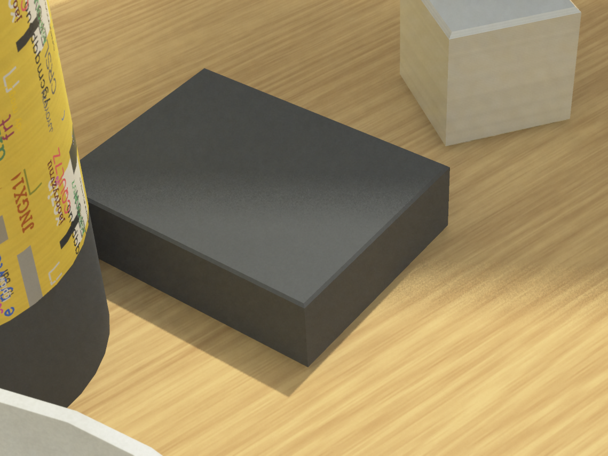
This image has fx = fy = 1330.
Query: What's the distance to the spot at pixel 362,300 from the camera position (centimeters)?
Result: 36.8 cm
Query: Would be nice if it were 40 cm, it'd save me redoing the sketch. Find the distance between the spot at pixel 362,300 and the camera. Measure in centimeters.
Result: 36.8 cm
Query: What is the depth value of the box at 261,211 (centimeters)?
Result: 37.1 cm
